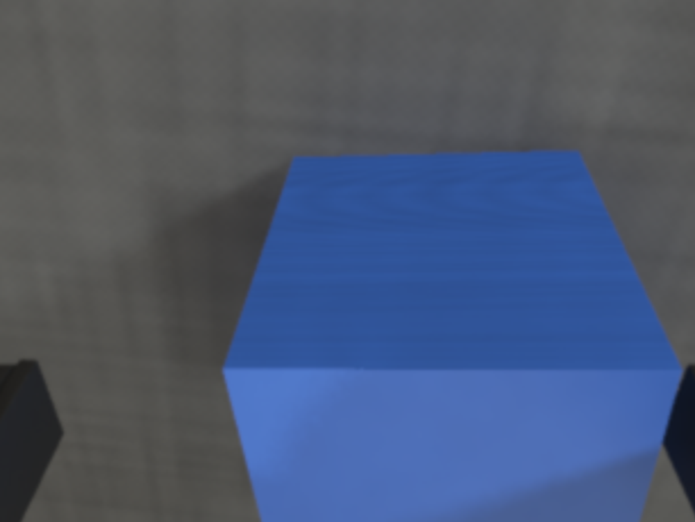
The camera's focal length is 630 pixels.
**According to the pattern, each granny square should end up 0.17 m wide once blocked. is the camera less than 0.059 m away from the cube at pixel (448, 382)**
Nope

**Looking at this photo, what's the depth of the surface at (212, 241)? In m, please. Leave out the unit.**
0.128

